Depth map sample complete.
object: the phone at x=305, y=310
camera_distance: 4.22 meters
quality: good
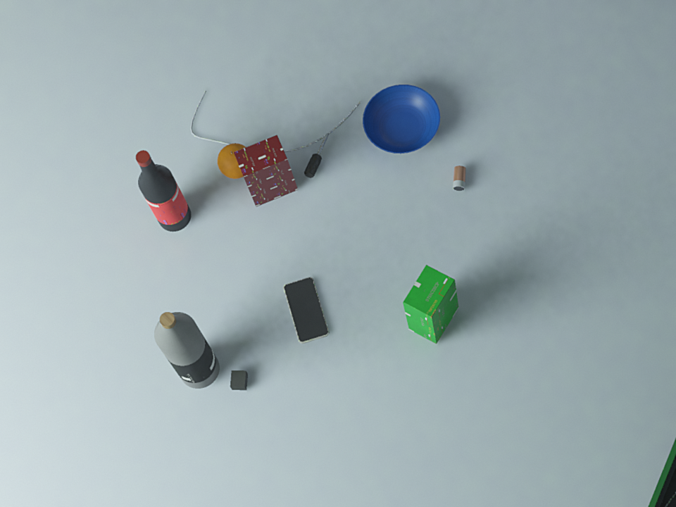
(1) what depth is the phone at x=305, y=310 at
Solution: 4.22 meters.
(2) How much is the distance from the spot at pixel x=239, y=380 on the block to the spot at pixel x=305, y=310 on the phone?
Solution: 0.27 meters.
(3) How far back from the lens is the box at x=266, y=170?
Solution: 4.2 meters.
